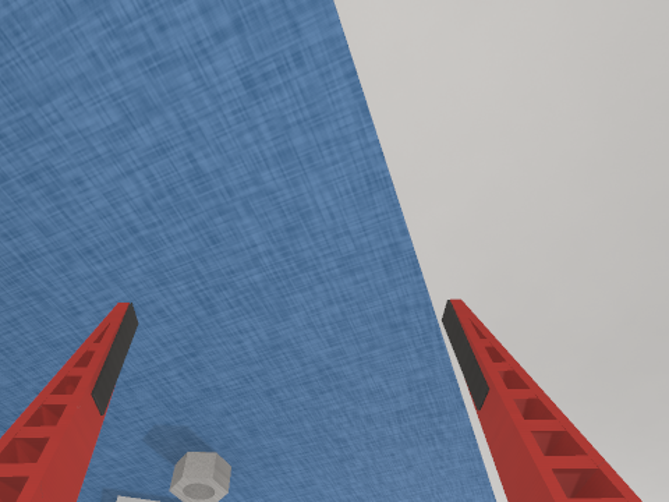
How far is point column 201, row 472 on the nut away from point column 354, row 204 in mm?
197 mm
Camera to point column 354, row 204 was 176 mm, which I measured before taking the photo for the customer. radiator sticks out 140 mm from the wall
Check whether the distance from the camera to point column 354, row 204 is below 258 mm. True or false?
true
